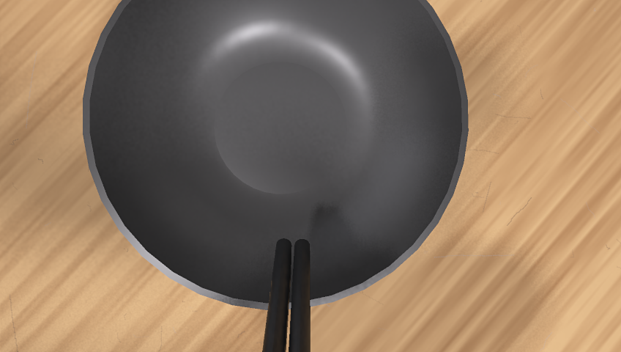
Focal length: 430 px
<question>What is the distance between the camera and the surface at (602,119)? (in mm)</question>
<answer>241 mm</answer>
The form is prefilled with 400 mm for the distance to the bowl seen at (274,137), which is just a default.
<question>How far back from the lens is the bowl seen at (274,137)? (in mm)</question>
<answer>225 mm</answer>
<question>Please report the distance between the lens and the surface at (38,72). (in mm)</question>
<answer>223 mm</answer>
